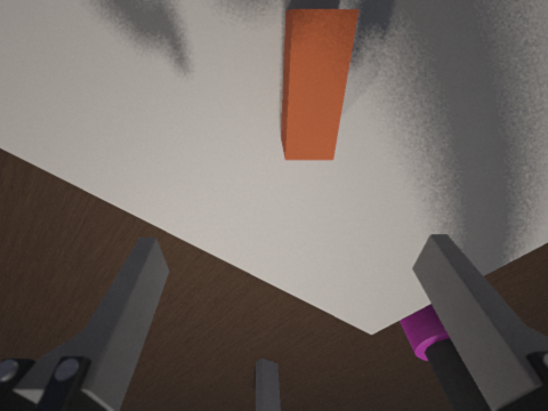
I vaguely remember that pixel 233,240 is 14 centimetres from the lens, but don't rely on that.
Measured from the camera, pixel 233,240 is 28.1 centimetres away.
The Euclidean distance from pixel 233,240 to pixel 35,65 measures 21.1 centimetres.
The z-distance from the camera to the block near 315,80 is 15.6 centimetres.
